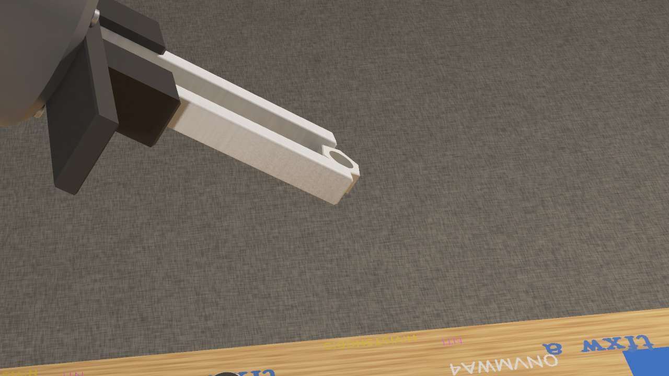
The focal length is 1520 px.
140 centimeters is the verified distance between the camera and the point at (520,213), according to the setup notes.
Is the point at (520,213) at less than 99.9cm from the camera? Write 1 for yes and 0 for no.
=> 0
